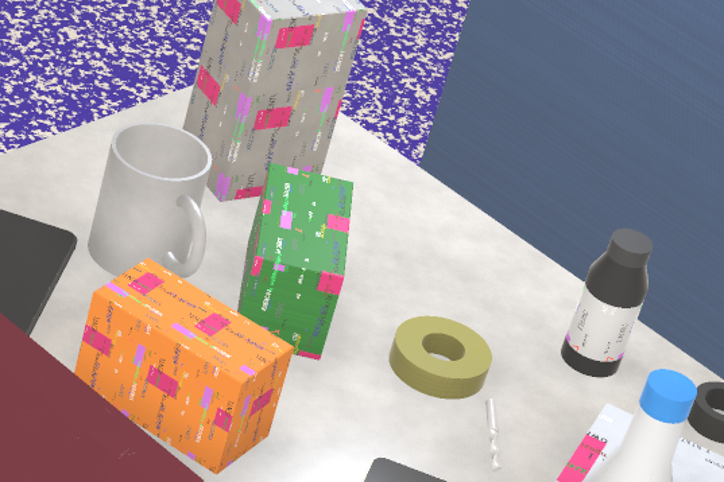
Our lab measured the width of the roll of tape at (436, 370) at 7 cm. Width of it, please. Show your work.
Real size = 7.0 cm (your figure)
So the width is 7.0 cm.
